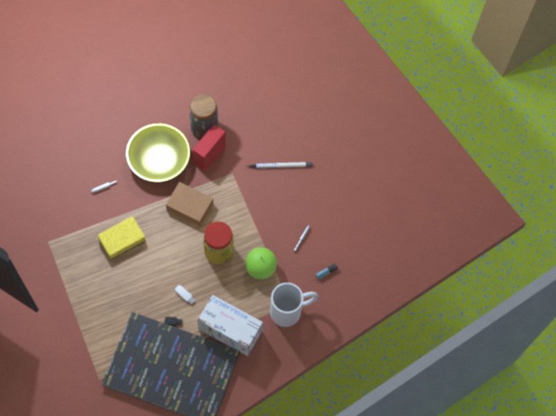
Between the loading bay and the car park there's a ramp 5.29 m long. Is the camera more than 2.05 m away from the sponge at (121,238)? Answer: Yep.
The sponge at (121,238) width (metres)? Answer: 0.06 m.
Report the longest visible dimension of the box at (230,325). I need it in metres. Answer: 0.13 m.
